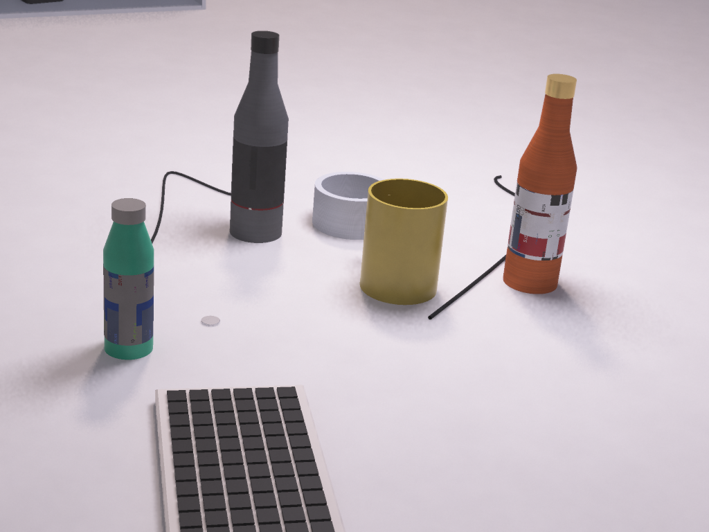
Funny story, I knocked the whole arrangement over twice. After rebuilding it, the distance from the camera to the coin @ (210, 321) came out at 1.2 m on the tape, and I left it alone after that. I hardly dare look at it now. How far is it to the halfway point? 0.6 m.
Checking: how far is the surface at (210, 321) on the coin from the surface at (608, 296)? 0.436 m.
